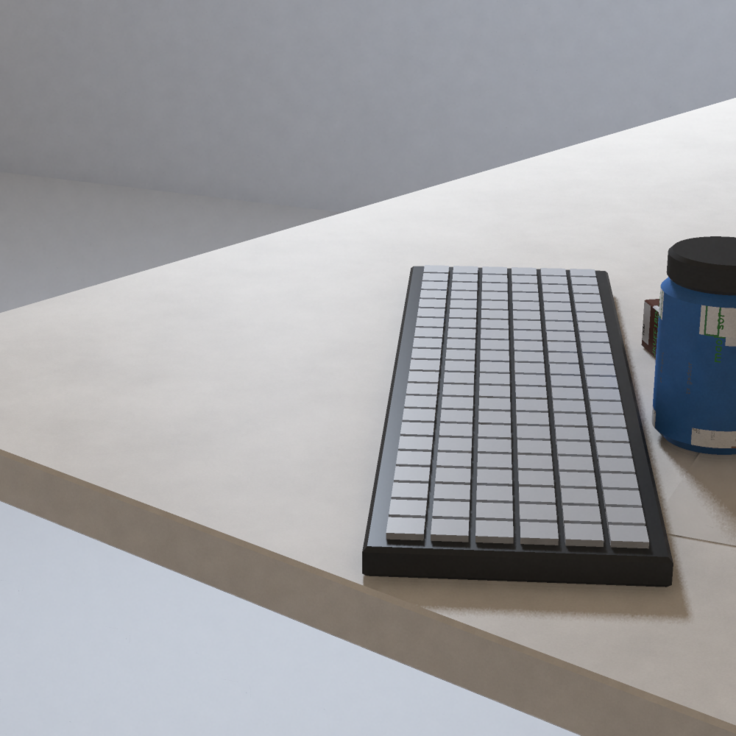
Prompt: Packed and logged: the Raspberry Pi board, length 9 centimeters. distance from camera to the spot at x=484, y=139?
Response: ~477.9 centimeters.

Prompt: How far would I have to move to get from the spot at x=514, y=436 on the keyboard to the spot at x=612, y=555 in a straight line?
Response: ~13.6 centimeters.

